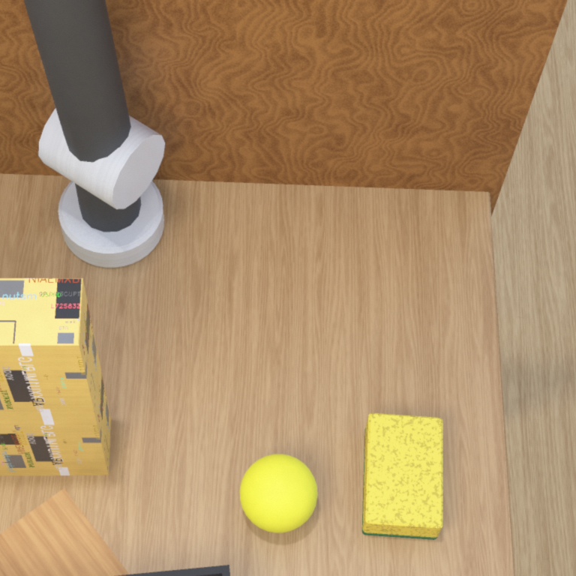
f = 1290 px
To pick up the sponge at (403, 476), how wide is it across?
2.7 in
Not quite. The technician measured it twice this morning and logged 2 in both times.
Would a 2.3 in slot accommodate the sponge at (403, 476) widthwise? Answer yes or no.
yes
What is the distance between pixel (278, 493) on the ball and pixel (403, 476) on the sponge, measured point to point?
3.4 in
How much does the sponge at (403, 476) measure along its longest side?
3.1 in
